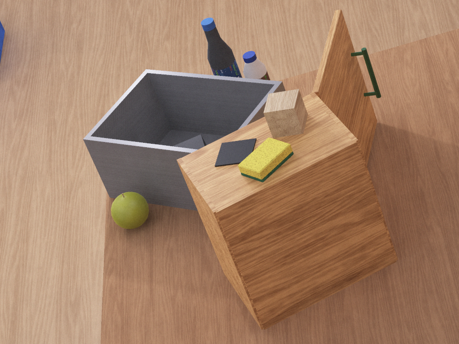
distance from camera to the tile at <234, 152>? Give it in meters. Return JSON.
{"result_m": 3.06}
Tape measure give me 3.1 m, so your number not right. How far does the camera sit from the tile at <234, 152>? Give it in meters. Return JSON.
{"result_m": 3.1}
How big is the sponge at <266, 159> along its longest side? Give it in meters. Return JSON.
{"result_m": 0.1}
